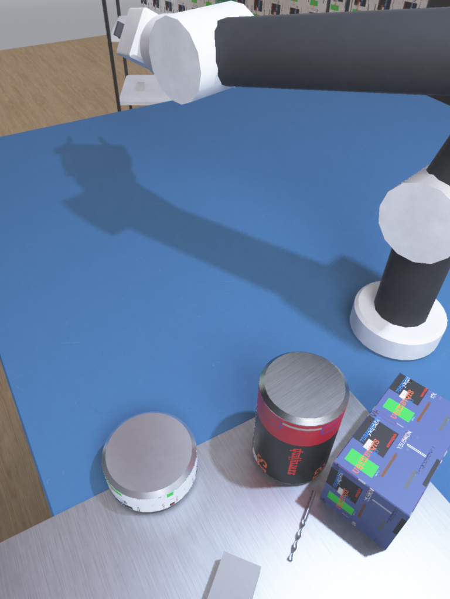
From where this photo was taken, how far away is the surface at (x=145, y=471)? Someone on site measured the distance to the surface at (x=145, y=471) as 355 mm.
You said it's 355 mm.
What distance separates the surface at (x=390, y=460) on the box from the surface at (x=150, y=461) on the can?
Straight line: 176 mm.
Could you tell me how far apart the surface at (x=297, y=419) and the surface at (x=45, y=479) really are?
Straight line: 214 mm.
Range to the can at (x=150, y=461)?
It's 361 mm away.
